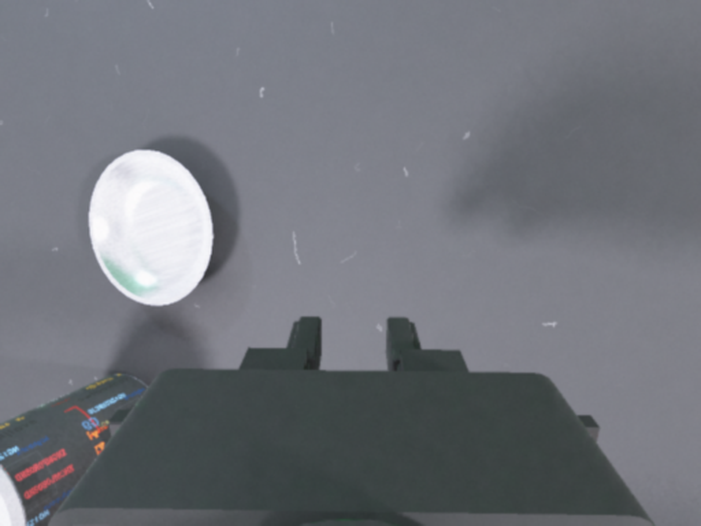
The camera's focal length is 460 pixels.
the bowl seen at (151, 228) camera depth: 309 millimeters
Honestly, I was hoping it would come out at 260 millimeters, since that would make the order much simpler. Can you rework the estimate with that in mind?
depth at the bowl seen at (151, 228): 309 millimeters
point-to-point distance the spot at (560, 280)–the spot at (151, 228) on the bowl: 253 millimeters
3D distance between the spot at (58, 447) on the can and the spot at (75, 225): 157 millimeters
